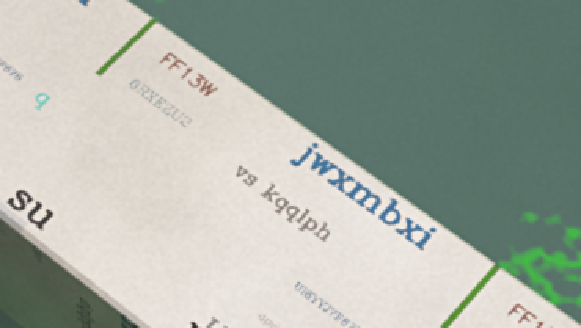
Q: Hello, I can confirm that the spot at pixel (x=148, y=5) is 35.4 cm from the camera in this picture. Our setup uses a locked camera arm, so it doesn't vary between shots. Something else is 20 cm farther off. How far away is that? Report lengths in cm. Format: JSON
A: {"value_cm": 55.4}
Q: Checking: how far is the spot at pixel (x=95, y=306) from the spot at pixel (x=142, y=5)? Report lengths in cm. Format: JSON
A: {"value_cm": 8.6}
